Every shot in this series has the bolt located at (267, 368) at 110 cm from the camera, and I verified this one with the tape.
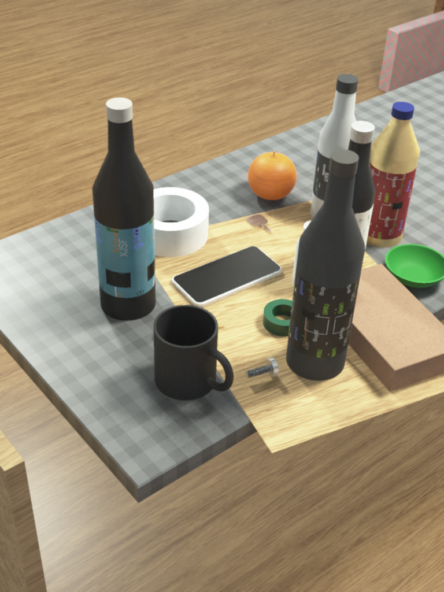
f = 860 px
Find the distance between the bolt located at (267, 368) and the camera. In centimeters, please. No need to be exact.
110 cm
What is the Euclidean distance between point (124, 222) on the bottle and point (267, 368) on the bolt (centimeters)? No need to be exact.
Approx. 26 cm
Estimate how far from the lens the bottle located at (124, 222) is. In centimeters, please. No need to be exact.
Approx. 108 cm
